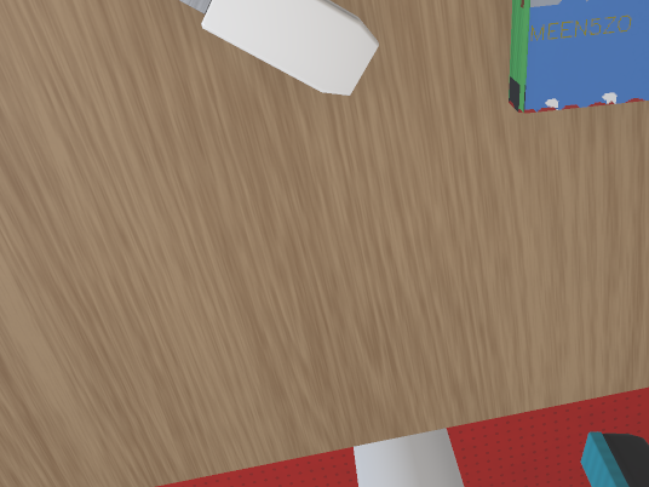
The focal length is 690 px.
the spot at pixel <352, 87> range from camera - 15.3 centimeters
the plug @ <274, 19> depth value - 14.5 centimeters
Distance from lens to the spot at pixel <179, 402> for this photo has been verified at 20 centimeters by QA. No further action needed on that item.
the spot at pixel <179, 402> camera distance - 20 centimeters
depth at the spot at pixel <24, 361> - 19 centimeters
